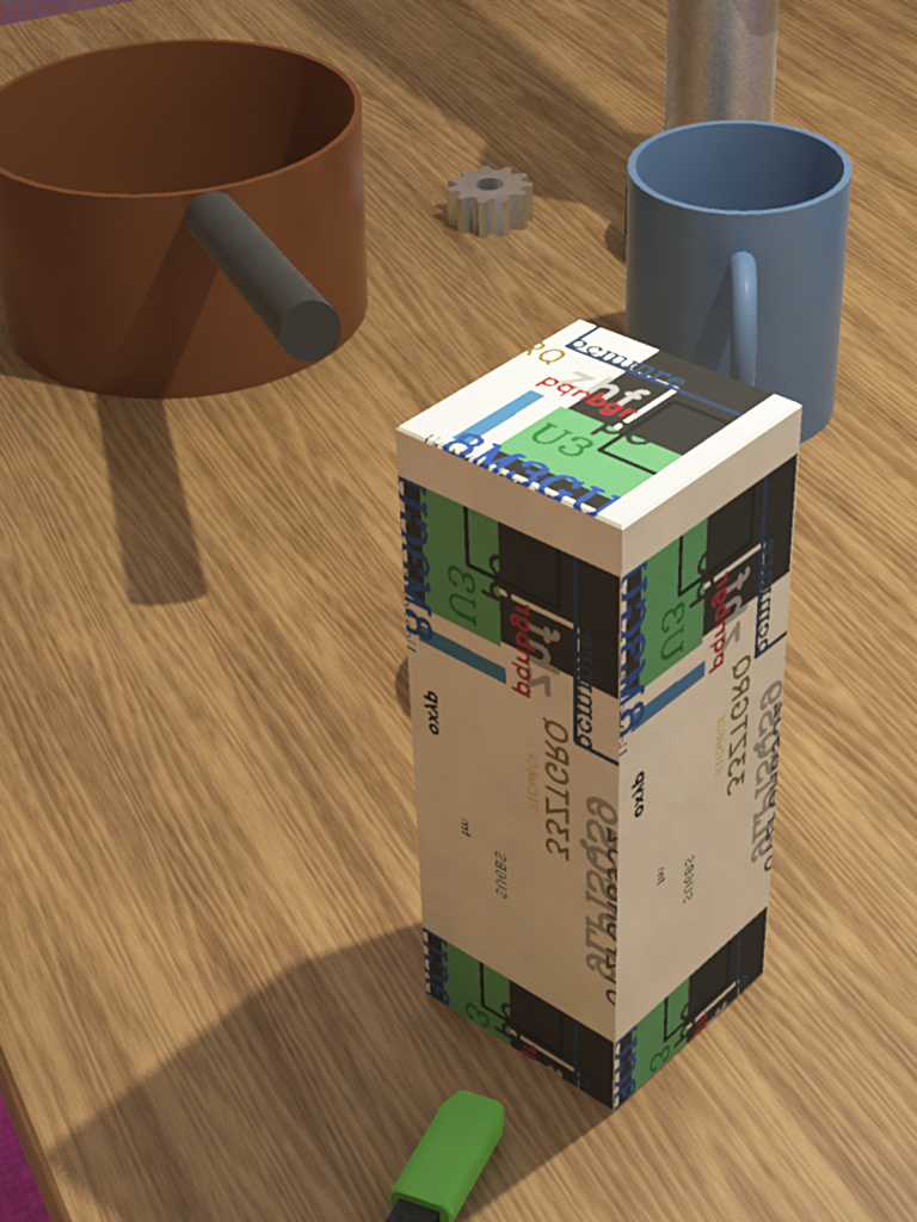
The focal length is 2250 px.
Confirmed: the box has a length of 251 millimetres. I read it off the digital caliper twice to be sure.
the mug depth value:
1005 millimetres
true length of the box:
251 millimetres
